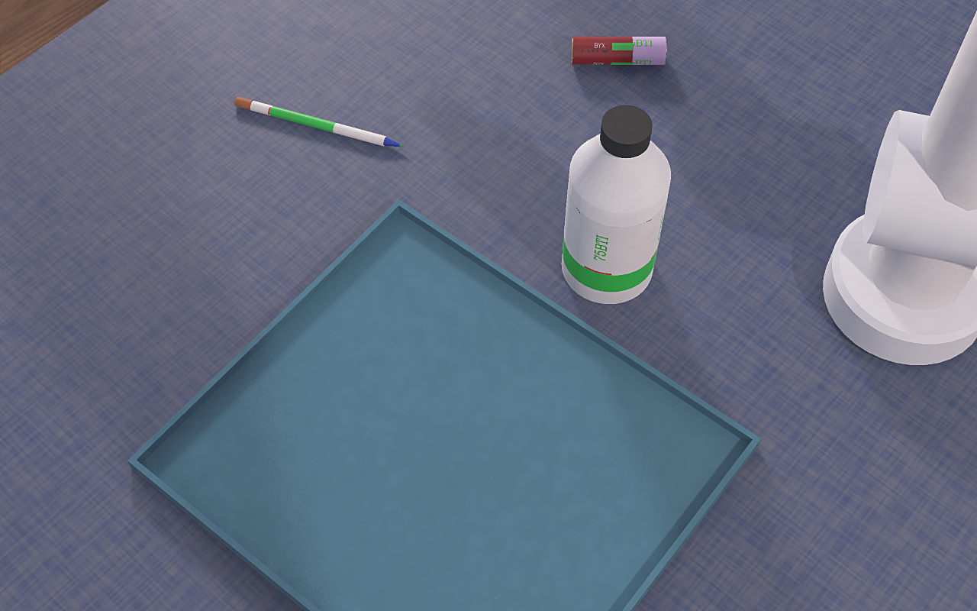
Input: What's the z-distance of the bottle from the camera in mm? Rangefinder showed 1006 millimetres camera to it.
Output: 1006 millimetres
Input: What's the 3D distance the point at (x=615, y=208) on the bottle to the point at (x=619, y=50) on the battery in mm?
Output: 293 millimetres
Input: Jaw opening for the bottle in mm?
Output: 77 millimetres
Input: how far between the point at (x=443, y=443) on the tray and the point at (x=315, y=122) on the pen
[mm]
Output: 352 millimetres
